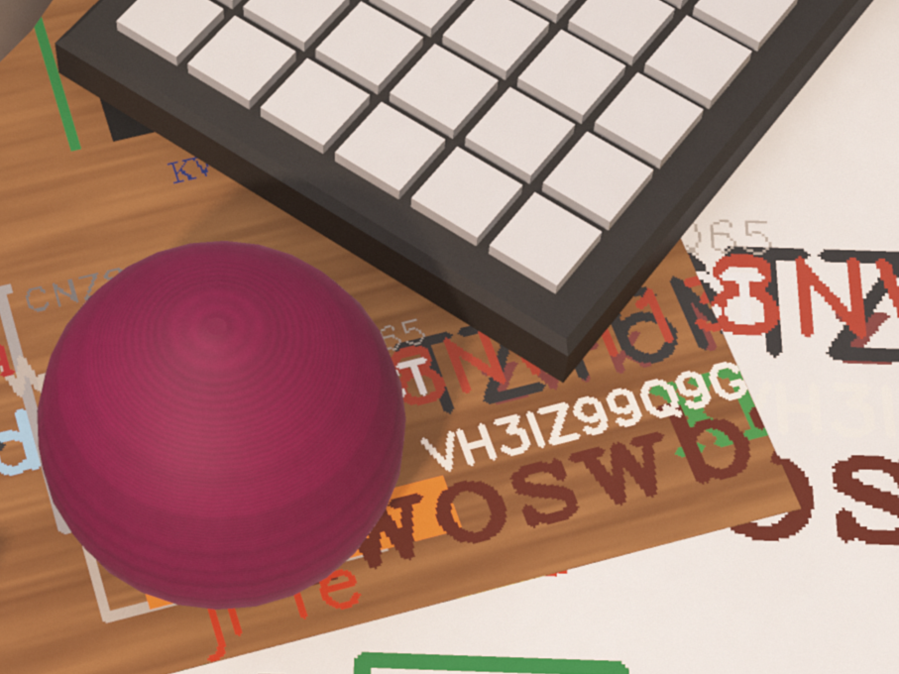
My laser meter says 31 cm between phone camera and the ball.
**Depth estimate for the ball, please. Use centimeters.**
31 centimeters

